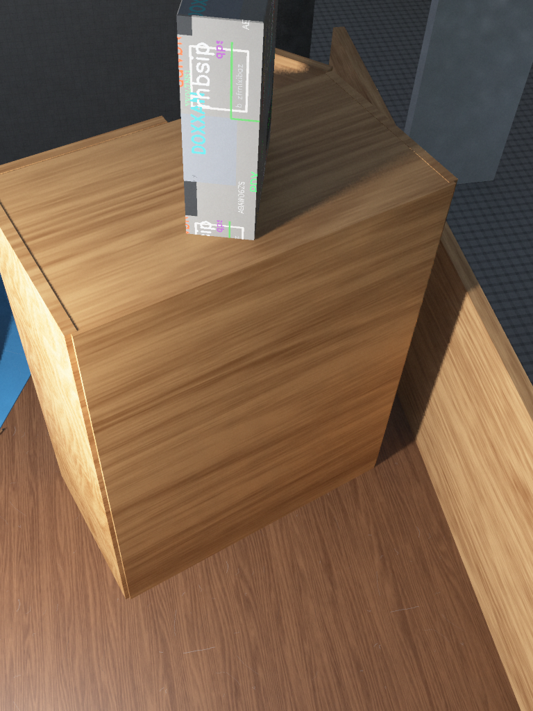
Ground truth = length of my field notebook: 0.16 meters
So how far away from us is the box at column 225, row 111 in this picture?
0.62 meters.
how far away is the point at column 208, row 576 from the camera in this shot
1.086 meters.
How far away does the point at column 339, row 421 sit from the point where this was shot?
1.024 meters.
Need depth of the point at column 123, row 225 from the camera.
0.727 meters.
